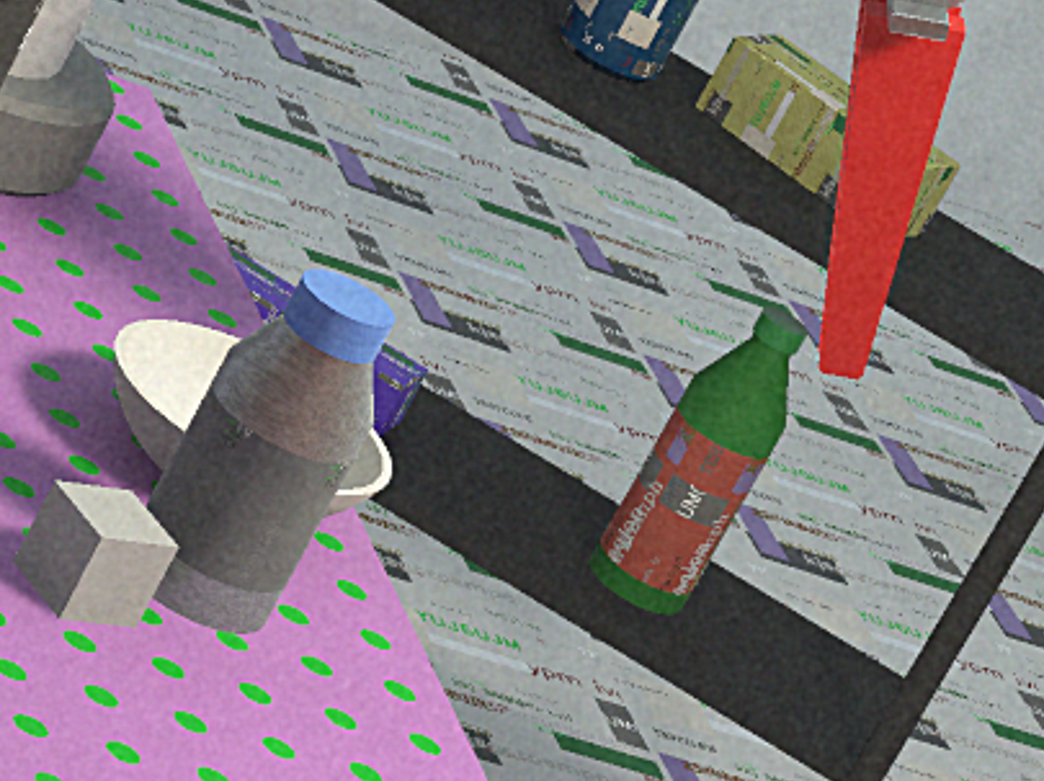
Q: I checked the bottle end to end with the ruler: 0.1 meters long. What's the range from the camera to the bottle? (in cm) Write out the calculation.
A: True size ≈ 10.0 cm, as given
Edges: (178, 614), (357, 283)
Size in the image = √((357 - 178)² + (614 - 283)²) = 376 px
Focal length ≈ 5480 px
Depth = focal length × true size / size in the image = 5480 × 10.0 / 376 = 145.7 cm
